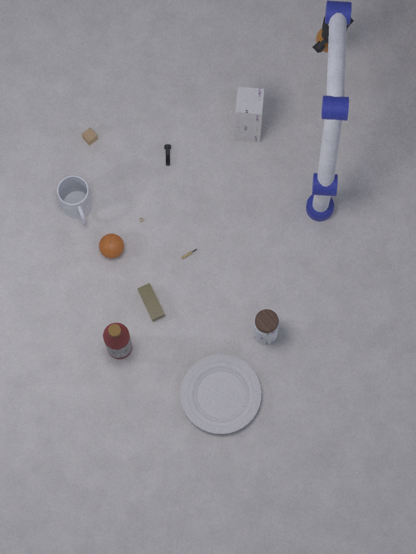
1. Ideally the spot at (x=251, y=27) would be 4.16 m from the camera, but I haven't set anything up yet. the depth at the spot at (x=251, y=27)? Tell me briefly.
Close to 3.73 m.
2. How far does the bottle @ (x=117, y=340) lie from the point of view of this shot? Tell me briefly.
3.34 m or so.
